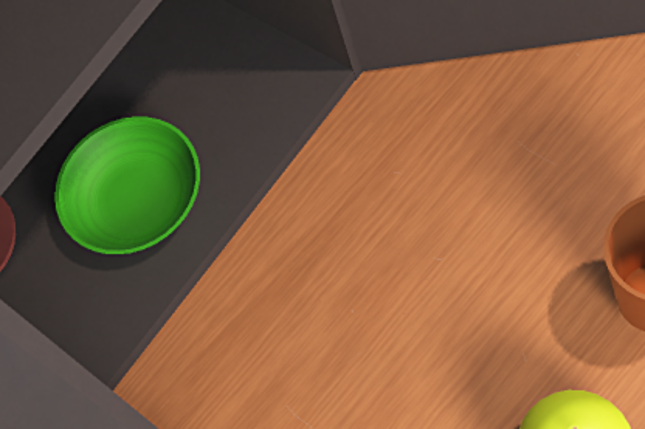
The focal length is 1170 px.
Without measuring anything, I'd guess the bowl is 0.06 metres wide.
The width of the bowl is 0.11 metres.
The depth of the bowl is 0.89 metres.
